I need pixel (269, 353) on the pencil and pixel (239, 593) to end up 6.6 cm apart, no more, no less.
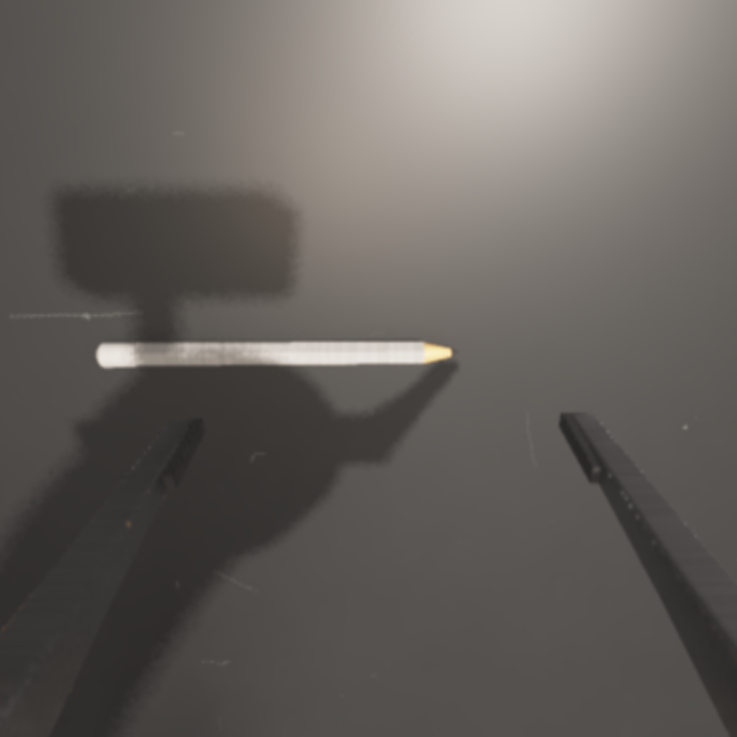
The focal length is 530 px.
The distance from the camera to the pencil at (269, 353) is 19.1 cm.
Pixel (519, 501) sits 23.5 cm from the camera.
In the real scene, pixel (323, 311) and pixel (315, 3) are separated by 9.3 cm, point to point.
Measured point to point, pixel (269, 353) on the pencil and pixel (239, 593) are 13.3 cm apart.
